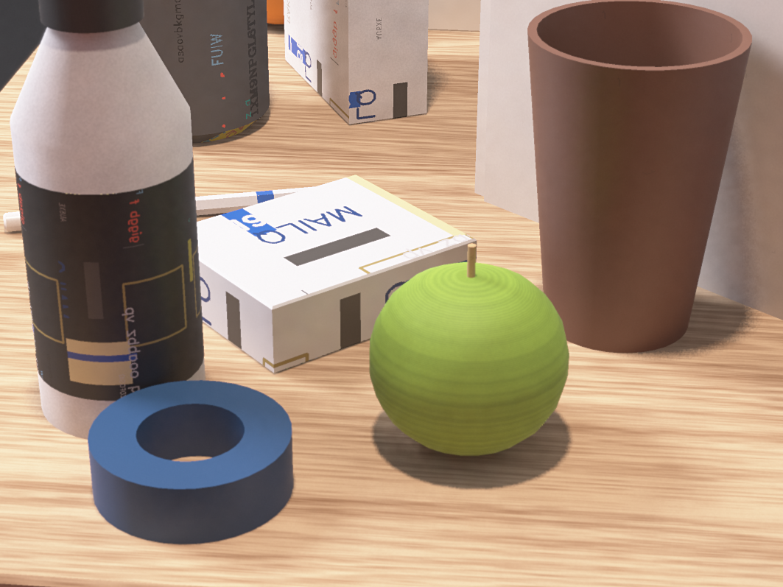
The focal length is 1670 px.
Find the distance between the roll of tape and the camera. 18.4 inches
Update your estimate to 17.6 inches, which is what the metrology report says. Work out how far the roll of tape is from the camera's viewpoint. 17.6 inches
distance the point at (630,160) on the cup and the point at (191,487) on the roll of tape 6.6 inches
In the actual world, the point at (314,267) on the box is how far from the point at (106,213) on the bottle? 4 inches
